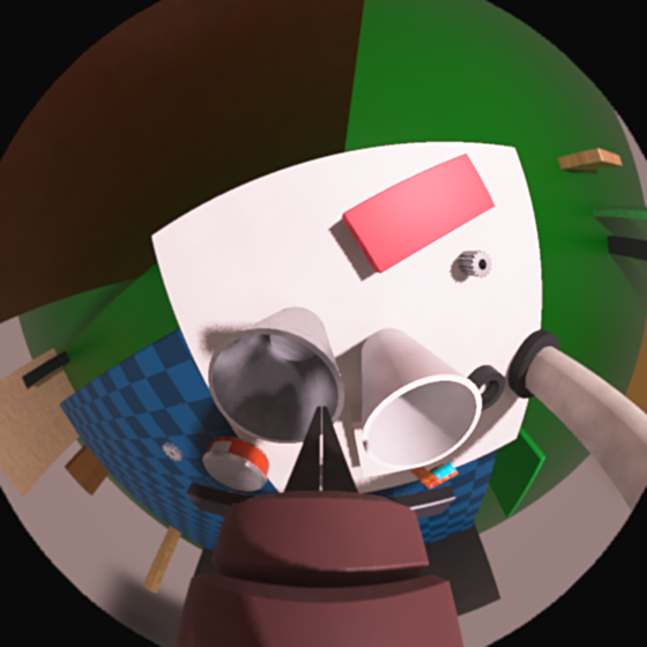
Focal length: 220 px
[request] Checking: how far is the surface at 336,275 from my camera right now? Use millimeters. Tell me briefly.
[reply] I'd estimate 179 millimetres.
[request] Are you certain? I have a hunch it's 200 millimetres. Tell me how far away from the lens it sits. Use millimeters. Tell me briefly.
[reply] Close to 179 millimetres.
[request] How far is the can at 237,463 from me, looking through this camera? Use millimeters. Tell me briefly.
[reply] 210 millimetres or so.
